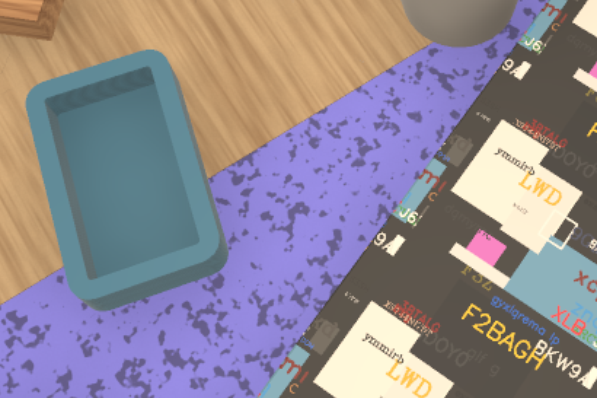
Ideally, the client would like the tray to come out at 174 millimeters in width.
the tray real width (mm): 61
